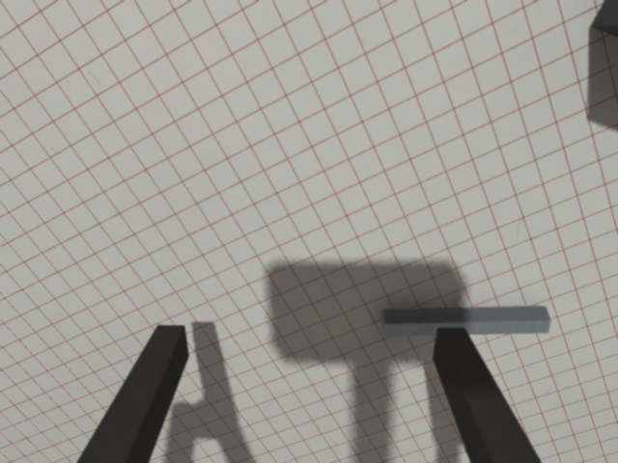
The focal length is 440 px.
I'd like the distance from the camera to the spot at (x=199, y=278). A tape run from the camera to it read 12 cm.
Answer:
12 cm
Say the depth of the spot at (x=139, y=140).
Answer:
approximately 10.5 cm
